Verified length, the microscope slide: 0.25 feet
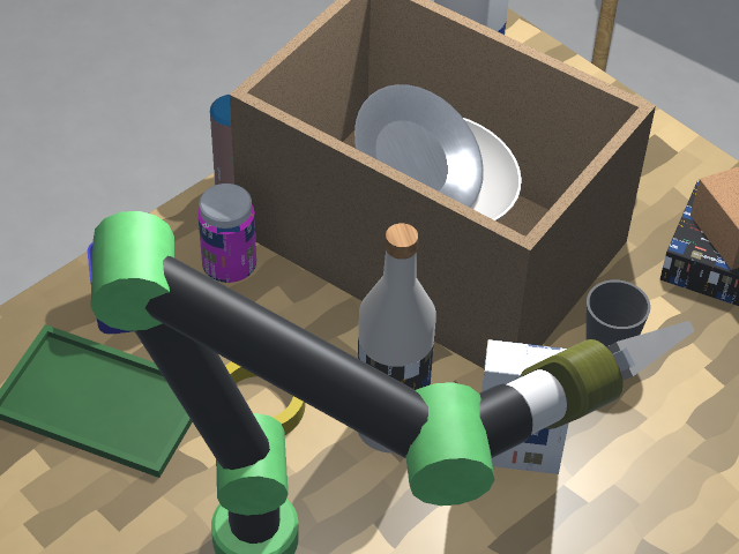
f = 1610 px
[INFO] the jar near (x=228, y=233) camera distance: 5.8 feet.
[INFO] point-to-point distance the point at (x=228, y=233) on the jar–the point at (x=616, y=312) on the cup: 1.4 feet.
